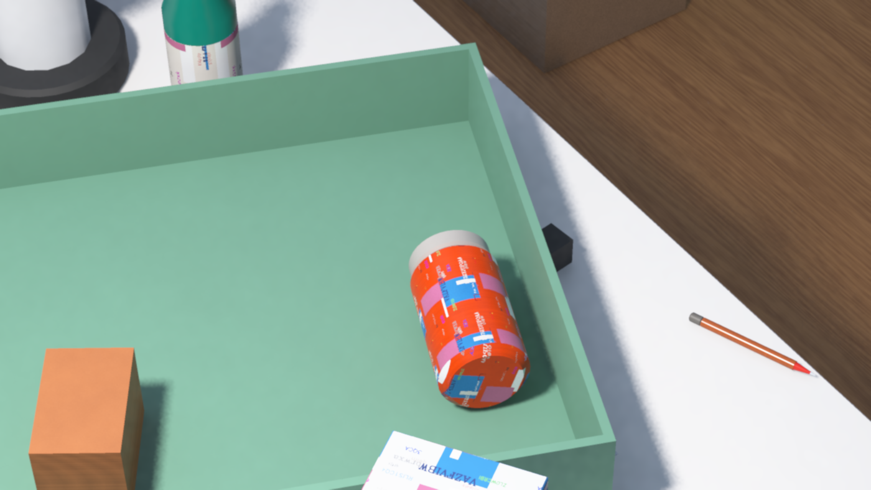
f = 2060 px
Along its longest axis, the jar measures 0.13 m.
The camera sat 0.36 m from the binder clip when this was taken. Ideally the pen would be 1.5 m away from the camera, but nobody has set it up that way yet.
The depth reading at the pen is 1.44 m.
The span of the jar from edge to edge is 0.06 m.
